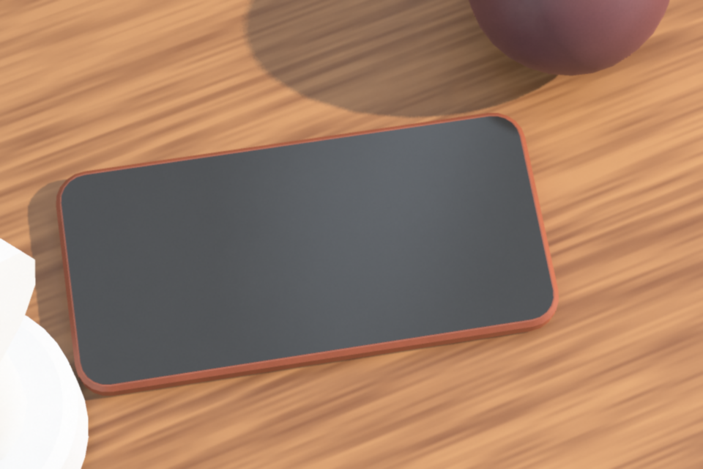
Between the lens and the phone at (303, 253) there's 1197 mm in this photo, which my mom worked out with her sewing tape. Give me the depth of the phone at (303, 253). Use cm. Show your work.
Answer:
Depth = 119.7 cm (as stated)
There's nothing to calculate: the depth is 119.7 cm.
